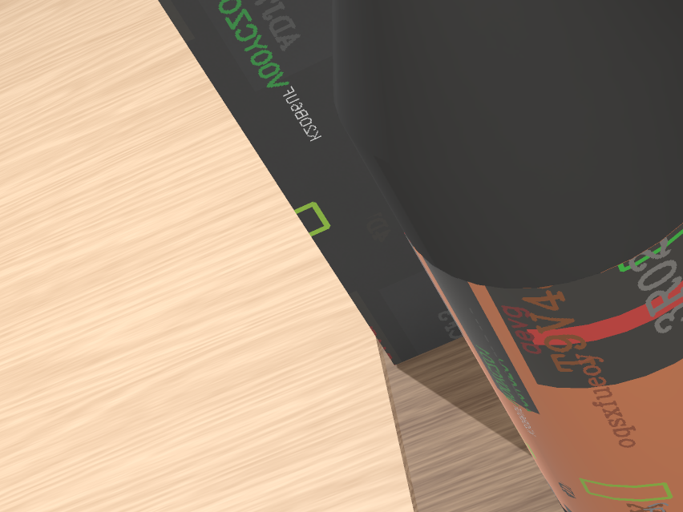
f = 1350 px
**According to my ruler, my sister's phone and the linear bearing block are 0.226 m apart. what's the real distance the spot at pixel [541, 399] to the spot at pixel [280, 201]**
1.372 m

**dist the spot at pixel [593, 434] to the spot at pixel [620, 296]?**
0.05 m

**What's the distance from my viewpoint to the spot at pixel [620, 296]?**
0.274 m

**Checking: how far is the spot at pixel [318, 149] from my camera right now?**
0.407 m

